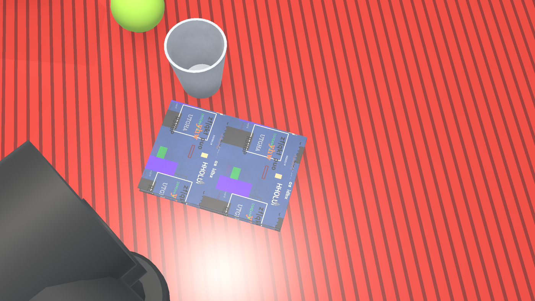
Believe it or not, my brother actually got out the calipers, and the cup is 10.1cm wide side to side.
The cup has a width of 10.1cm.
